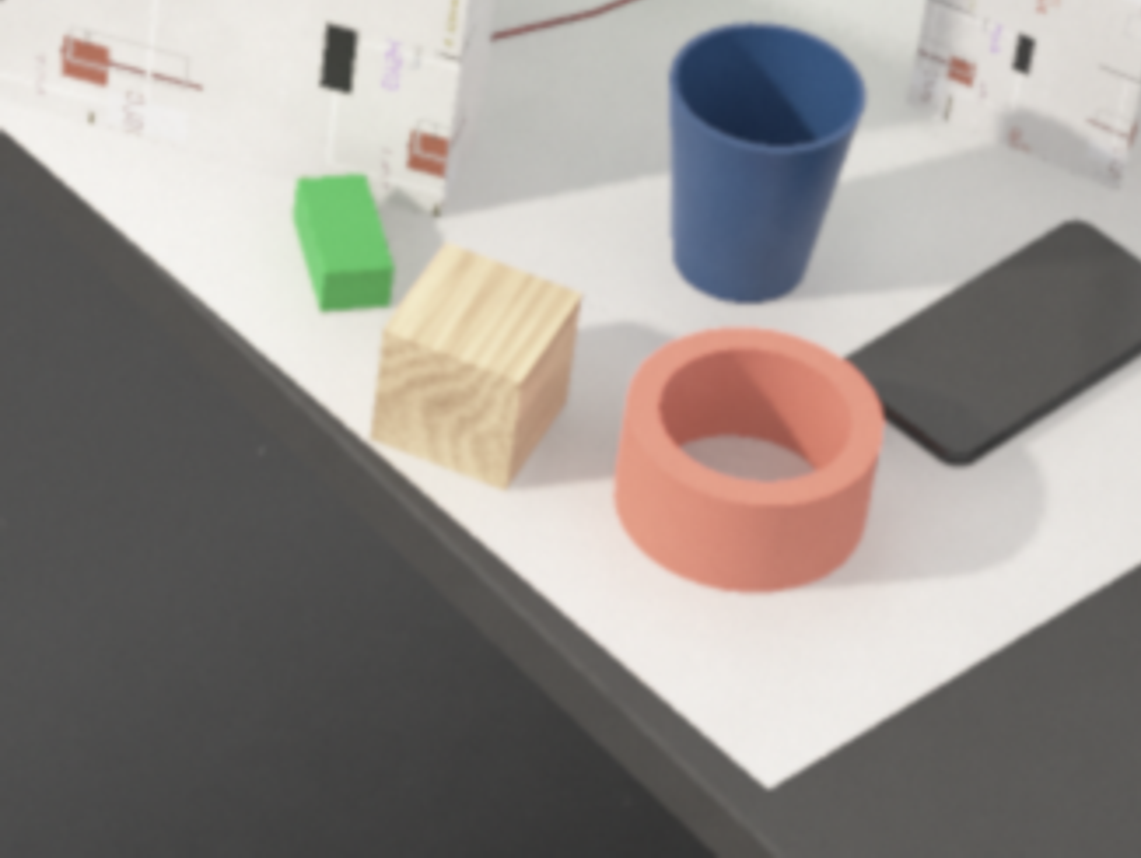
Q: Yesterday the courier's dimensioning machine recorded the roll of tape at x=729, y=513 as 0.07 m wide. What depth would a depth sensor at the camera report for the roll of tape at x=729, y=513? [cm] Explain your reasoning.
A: Physical size ≈ 7.0 cm (your figure)
Endpoints: (620, 440), (873, 479)
Size in pixels = √((873 − 620)² + (479 − 440)²) = 256 px
Focal length ≈ 6560 px
Depth = focal length × physical size ÷ size in pixels = 6560 × 7.0 ÷ 256 = 179.4 cm
